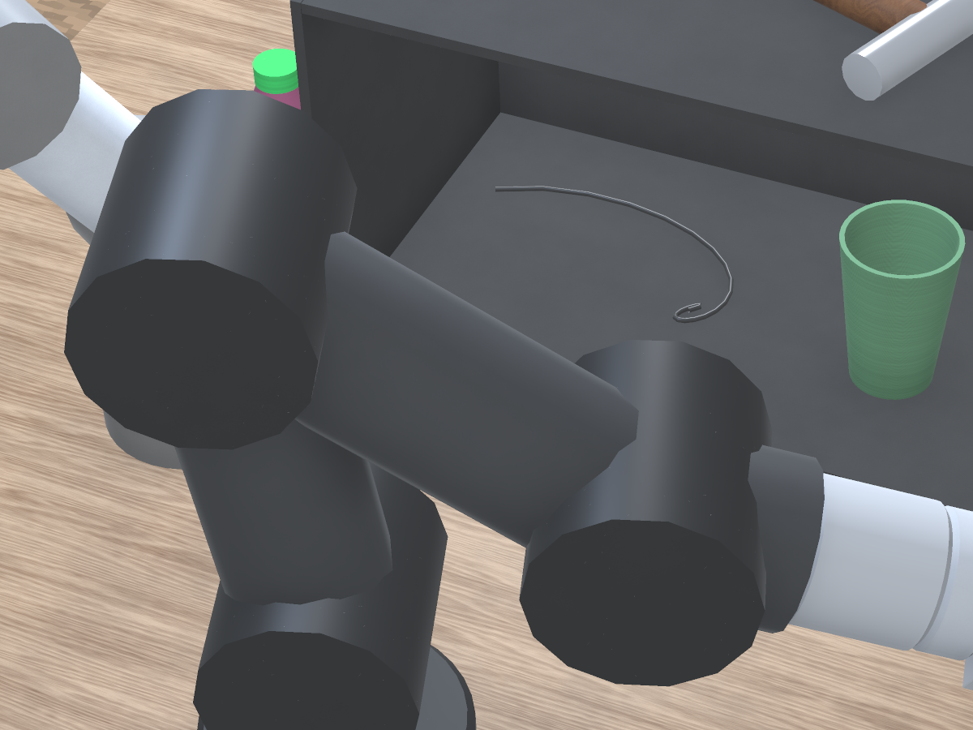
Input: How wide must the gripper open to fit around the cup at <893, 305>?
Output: 0.06 m
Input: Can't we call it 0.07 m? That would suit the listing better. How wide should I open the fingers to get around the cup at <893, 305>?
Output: 0.06 m
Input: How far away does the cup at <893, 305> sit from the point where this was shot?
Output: 1.52 m
